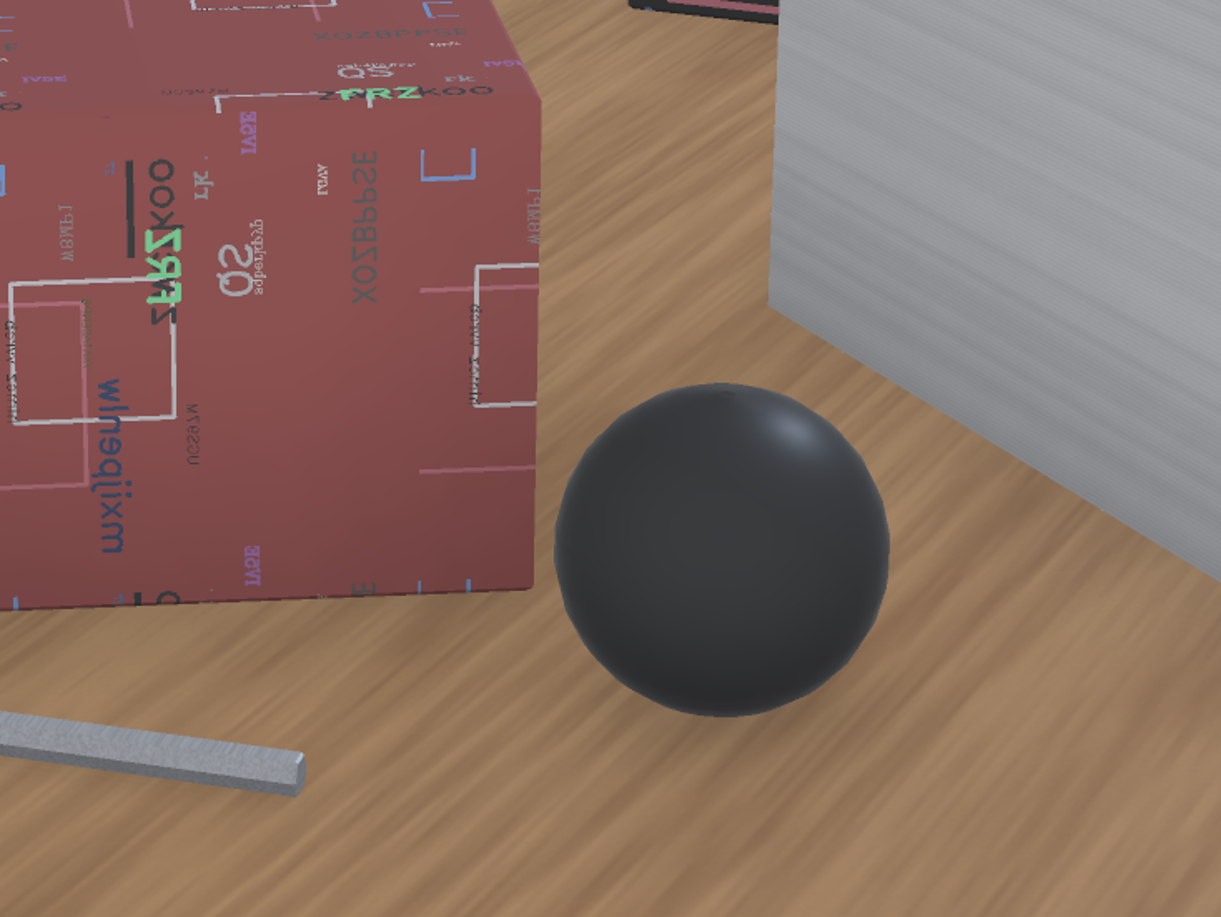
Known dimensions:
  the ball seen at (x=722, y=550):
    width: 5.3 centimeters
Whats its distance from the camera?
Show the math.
Real span ≈ 5.3 cm (your figure)
Endpoints: (554, 550), (889, 550)
Span in the image = 889 - 554 = 335 px
Focal length ≈ 4050 px
Distance from the camera = focal length × real span / span in the image = 4050 × 5.3 / 335 = 64.1 cm
